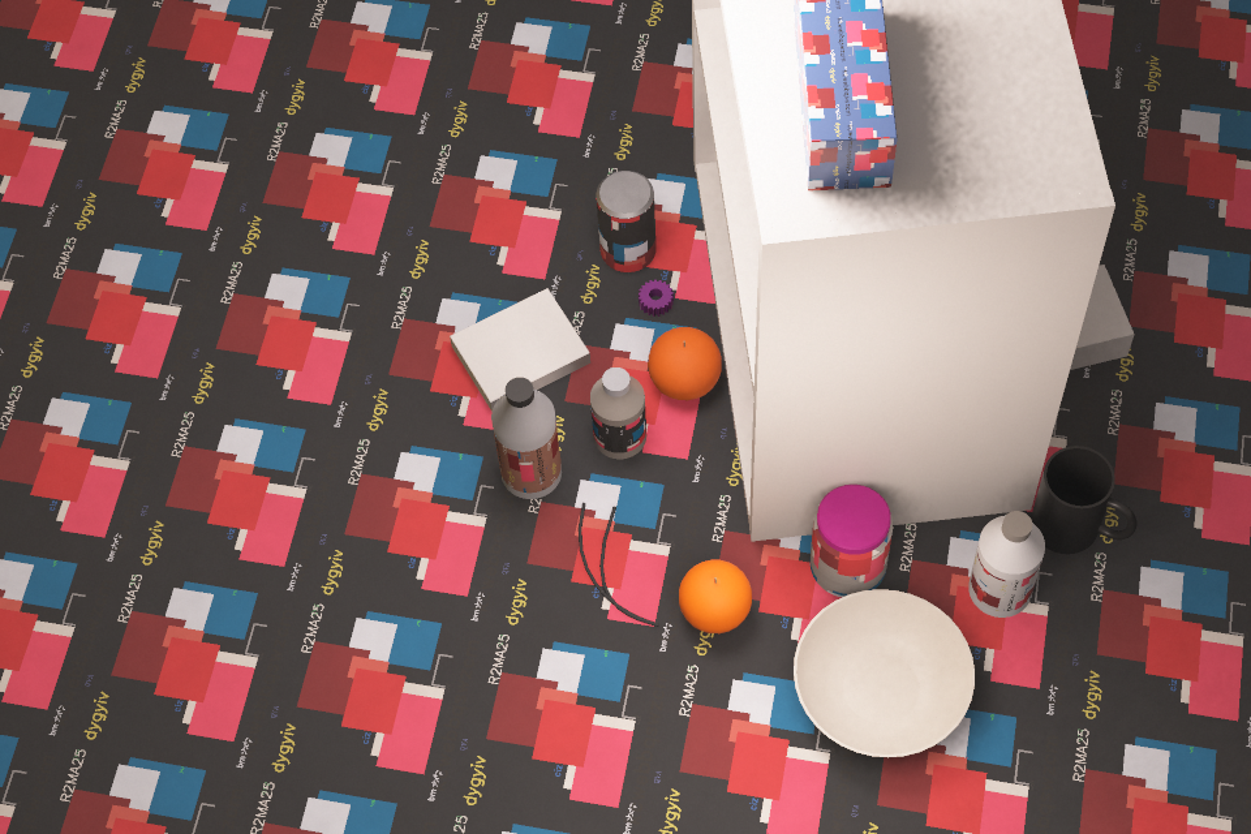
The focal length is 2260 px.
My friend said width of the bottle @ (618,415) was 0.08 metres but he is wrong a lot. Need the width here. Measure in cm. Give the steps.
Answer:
Depth ≈ 247.0 cm
Edges: (592, 413), (644, 413)
Apparent size = 644 - 592 = 52 px
Physical size = depth · apparent size / focal length = 247.0 · 52 / 2260 = 5.7 cm
